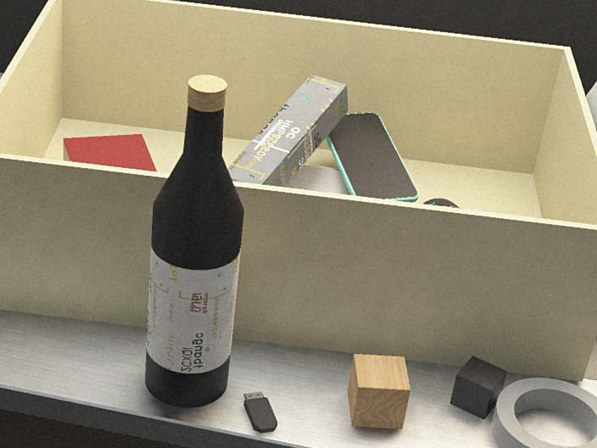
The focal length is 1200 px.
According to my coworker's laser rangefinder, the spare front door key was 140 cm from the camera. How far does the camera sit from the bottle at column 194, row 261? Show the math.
True size ≈ 7.3 cm
Endpoints: (152, 239), (240, 243)
Size in pixels = √((240 − 152)² + (243 − 239)²) = 88 px
Depth = focal length × true size / size in pixels = 1200 × 7.3 / 88 = 99.5 cm
